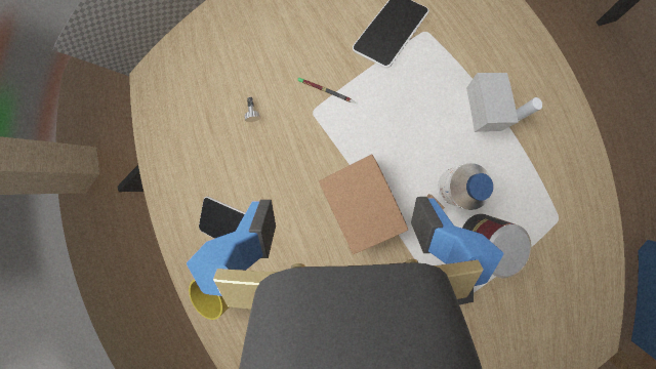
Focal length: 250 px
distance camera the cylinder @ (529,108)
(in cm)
26.6 centimetres
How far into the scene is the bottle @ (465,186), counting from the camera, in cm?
25.7 centimetres
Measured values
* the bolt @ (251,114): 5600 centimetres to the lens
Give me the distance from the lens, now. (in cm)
That 5600 centimetres doesn't fit this picture. I'd estimate 41.6 centimetres.
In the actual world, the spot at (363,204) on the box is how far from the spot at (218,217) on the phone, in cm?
29.4 centimetres
